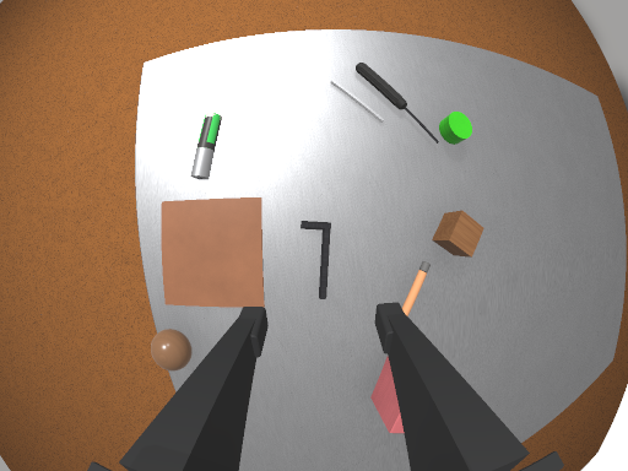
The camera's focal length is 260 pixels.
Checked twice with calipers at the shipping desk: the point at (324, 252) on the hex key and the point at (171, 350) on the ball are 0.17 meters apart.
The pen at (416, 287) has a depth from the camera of 0.248 meters.
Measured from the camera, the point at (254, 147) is 0.245 meters away.
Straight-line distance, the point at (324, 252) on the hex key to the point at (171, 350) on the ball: 0.17 meters.
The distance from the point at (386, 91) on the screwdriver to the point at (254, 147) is 0.152 meters.
